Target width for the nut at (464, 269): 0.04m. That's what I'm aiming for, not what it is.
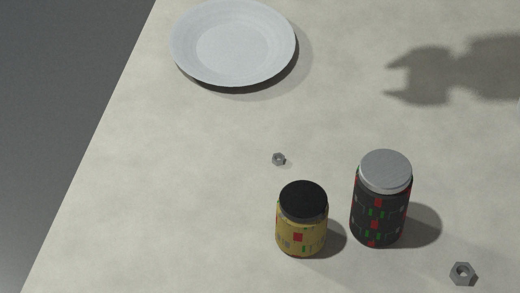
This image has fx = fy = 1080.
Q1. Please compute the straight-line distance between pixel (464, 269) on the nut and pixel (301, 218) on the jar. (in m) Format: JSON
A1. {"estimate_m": 0.27}

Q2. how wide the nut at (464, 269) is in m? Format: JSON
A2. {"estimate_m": 0.03}

